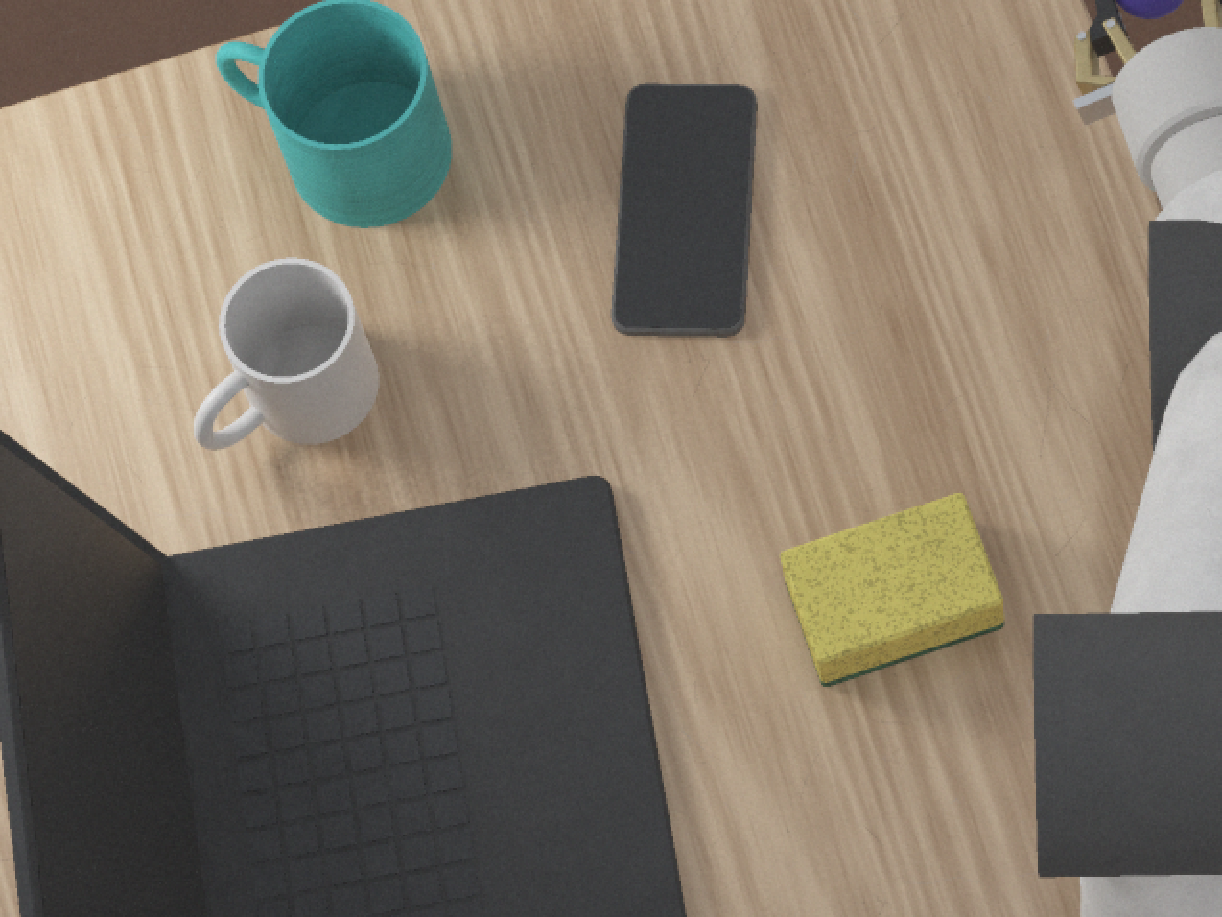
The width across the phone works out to 0.07m.
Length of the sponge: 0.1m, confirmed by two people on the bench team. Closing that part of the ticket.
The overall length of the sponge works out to 0.1m.
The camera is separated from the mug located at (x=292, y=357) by 2.31m.
